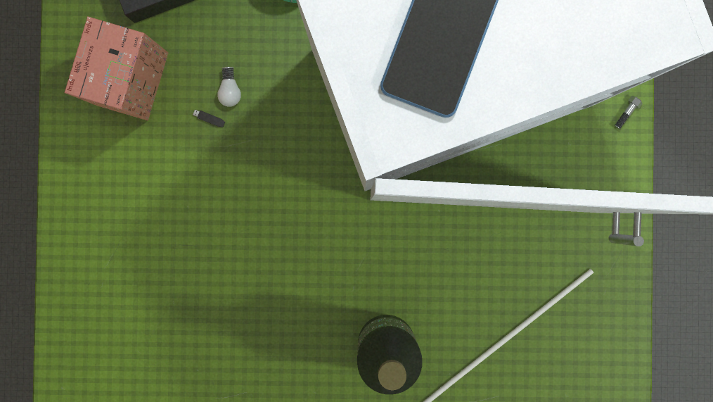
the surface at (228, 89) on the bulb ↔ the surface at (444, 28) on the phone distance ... 58 centimeters
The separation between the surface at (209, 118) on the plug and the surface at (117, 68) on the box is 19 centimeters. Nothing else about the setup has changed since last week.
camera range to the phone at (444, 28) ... 96 centimeters
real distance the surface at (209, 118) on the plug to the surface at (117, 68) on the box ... 19 centimeters
